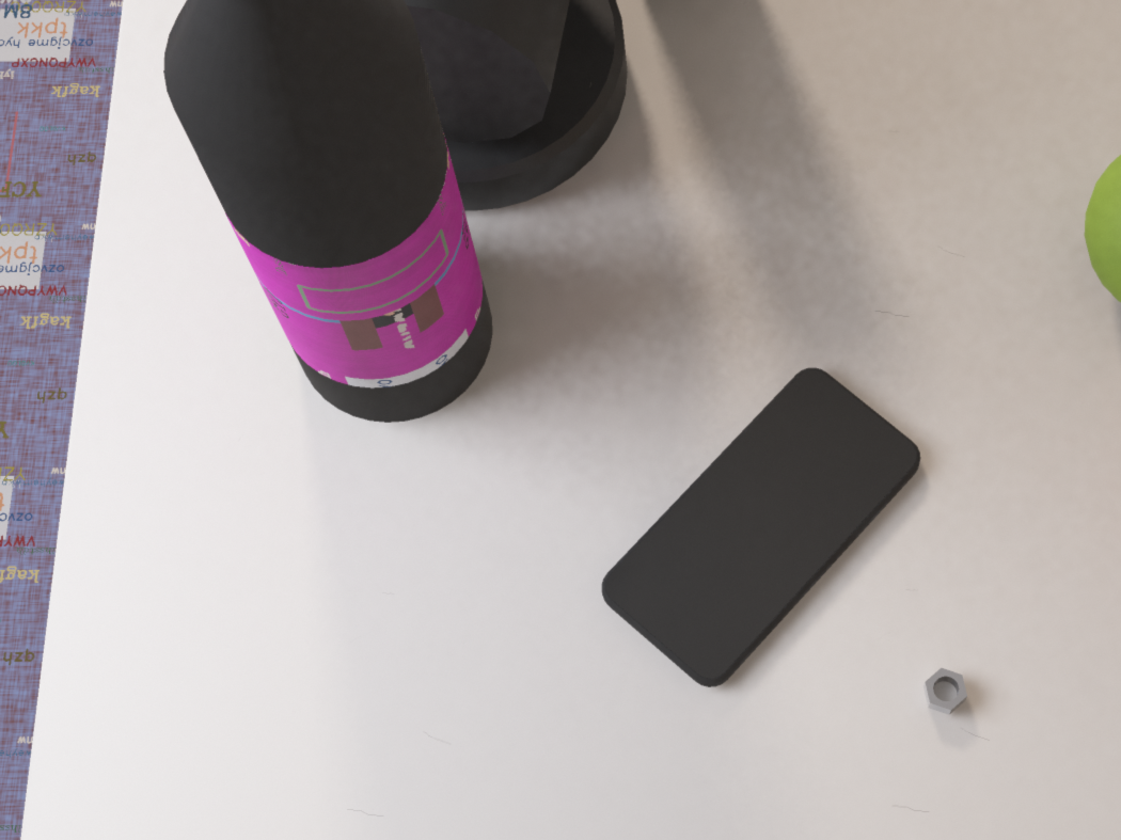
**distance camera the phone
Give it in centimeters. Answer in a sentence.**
The phone is at a depth of 89.3 cm.

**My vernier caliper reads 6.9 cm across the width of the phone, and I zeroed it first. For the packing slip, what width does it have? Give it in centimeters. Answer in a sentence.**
In reality, the phone is 6.9 cm wide.

